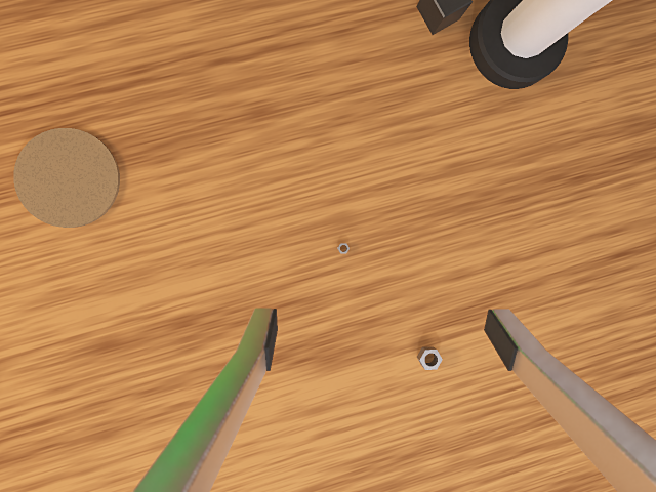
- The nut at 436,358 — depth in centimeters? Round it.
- It's roughly 38 centimetres from the lens.
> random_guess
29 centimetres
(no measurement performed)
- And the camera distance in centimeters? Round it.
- Depth: 38 centimetres.
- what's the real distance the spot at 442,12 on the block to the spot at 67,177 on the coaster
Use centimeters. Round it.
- Just about 37 centimetres.
